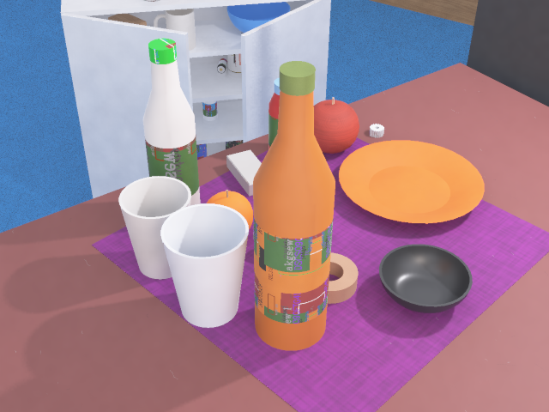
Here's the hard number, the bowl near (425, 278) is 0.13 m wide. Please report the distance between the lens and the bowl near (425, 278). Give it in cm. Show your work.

True size ≈ 13.0 cm (from the question)
Endpoints: (380, 278), (472, 278)
Size in pixels = 472 - 380 = 92 px
Focal length ≈ 750 px
Distance from the camera = focal length · true size / size in pixels = 750 · 13.0 / 92 = 106.0 cm
